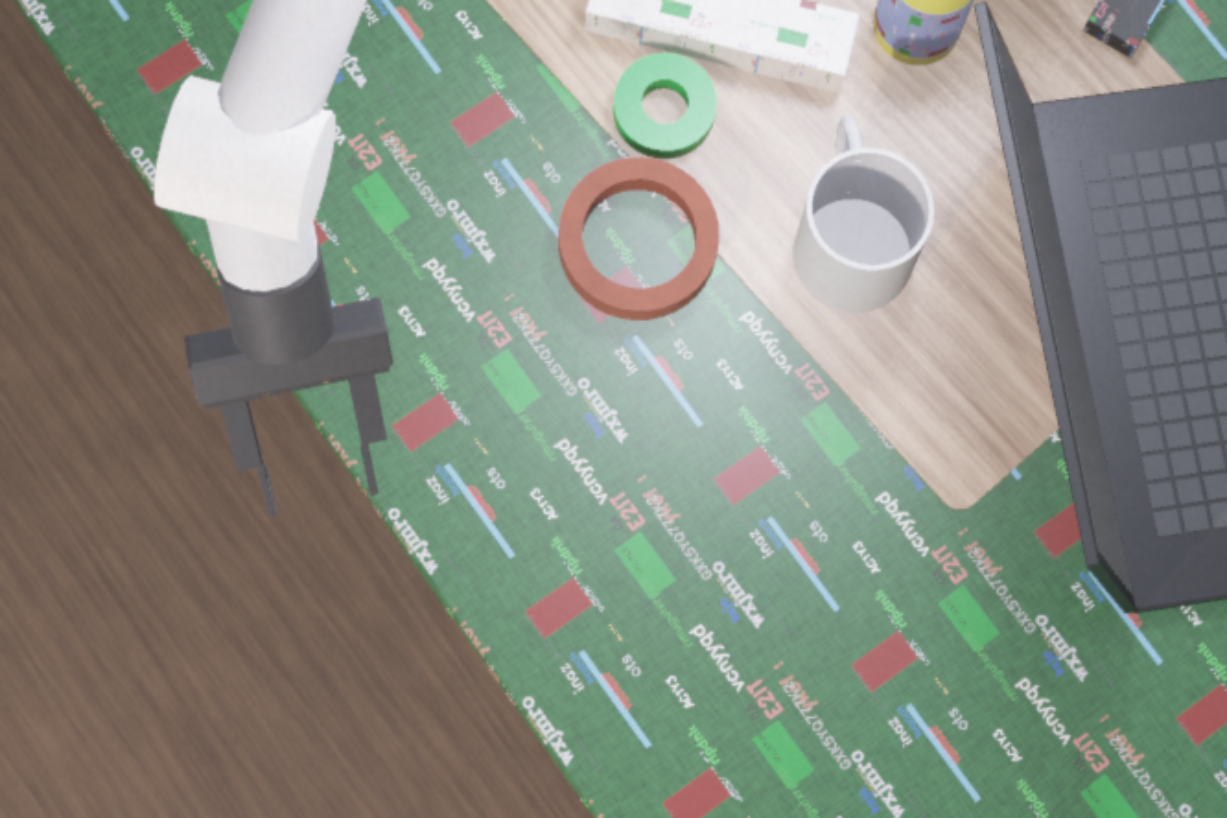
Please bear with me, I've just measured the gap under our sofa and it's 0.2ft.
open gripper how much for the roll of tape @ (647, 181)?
0.3ft.
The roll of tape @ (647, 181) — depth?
6.6ft.
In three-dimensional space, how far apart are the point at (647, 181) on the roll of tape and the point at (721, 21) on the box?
0.4ft.
